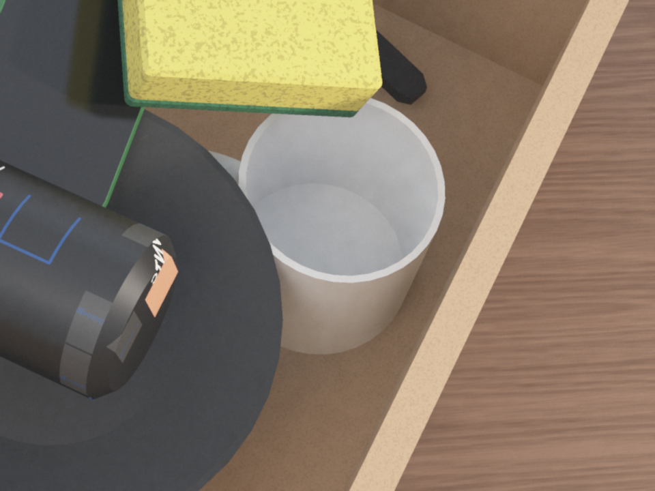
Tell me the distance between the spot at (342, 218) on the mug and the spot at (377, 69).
Just about 13.7 cm.
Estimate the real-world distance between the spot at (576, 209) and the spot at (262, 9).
My estimate is 22.9 cm.
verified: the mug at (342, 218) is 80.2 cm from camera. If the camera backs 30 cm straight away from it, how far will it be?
That comes to 110.2 cm.
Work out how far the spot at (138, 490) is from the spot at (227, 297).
8.8 cm
